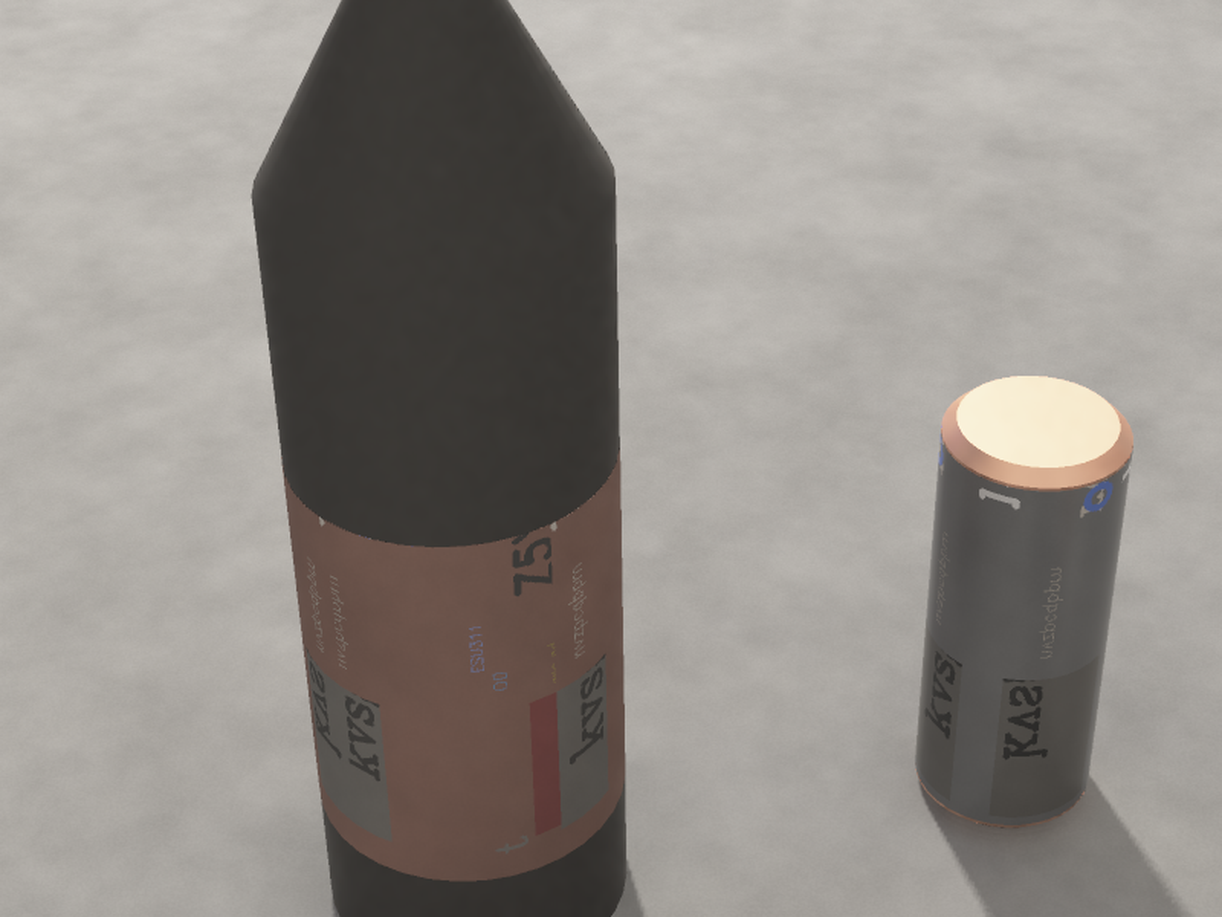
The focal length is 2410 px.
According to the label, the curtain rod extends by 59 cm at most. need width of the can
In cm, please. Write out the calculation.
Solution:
Depth ≈ 69.2 cm
Endpoints: (927, 594), (1110, 608)
Apparent size = √((1110 - 927)² + (608 - 594)²) = 184 px
Physical size = depth · apparent size / focal length = 69.2 · 184 / 2410 = 5.3 cm
